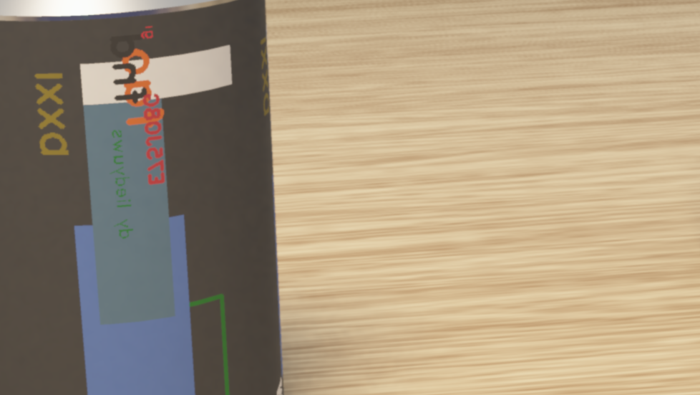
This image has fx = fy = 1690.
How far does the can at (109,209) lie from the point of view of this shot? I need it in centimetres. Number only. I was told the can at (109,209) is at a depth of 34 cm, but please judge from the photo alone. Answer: 34.6
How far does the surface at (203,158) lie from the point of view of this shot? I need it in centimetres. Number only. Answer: 35.2
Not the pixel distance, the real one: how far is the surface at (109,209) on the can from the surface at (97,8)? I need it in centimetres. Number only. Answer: 4.1
